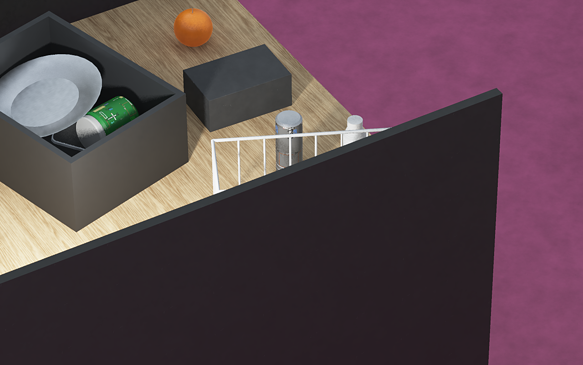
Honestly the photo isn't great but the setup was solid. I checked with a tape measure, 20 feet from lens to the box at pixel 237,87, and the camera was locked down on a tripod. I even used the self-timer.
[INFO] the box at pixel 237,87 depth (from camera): 20 feet
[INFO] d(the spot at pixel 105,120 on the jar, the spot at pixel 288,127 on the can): 1.3 feet
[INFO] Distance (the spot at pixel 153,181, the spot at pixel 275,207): 2.2 feet
